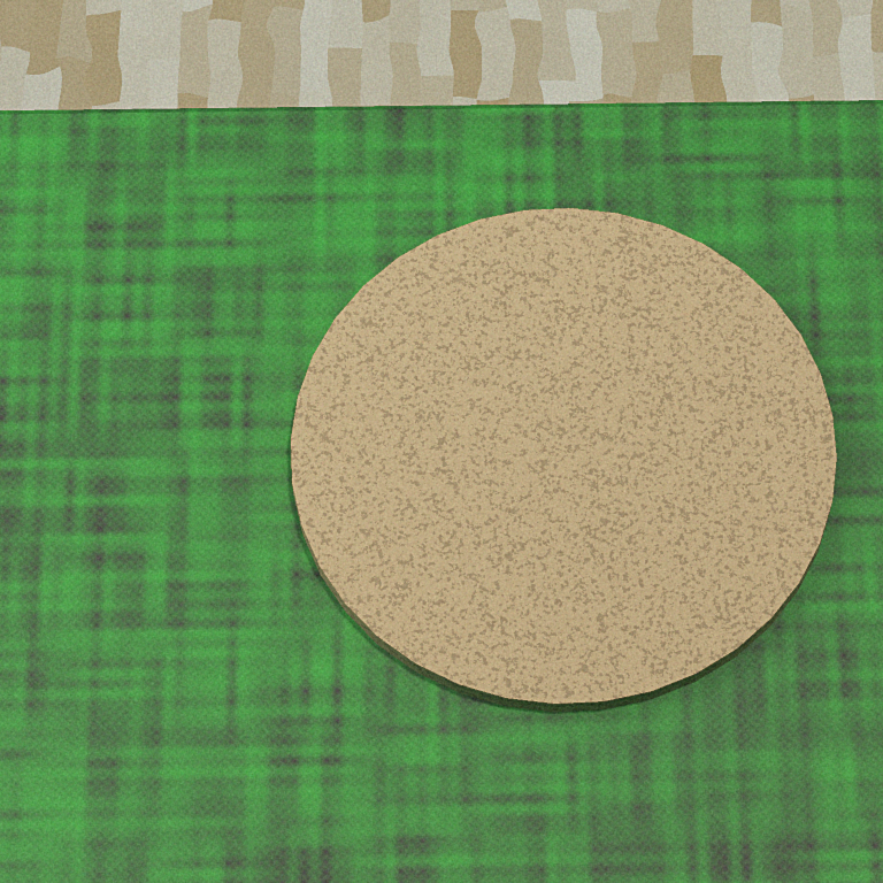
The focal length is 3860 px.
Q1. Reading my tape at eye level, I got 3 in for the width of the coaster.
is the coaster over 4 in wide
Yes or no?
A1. No.

